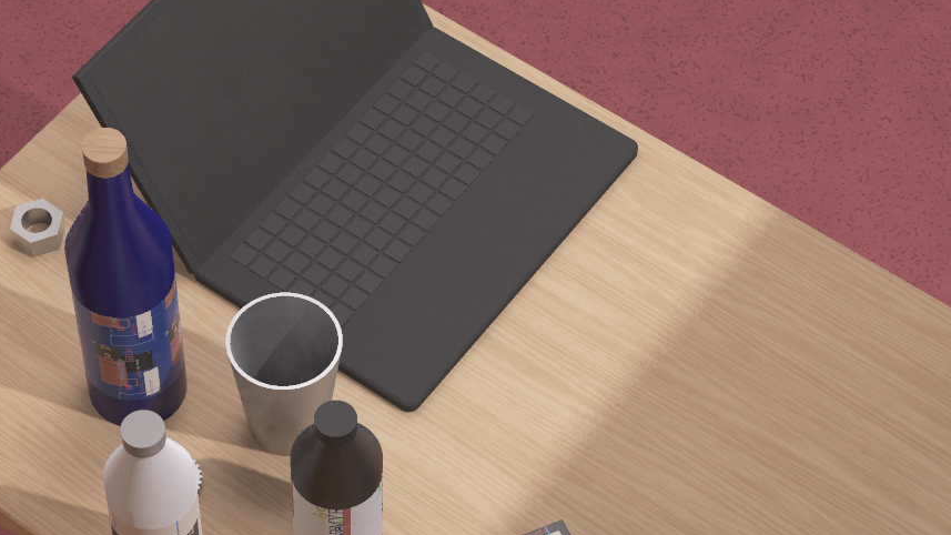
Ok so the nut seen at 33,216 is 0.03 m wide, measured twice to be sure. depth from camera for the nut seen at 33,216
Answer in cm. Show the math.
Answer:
Physical size ≈ 3.0 cm (given)
Edge pixels: (11, 235), (63, 220)
Size in pixels = √((63 - 11)² + (235 - 220)²) = 54 px
Focal length ≈ 2560 px
Depth = focal length × physical size / size in pixels = 2560 × 3.0 / 54 = 142.2 cm
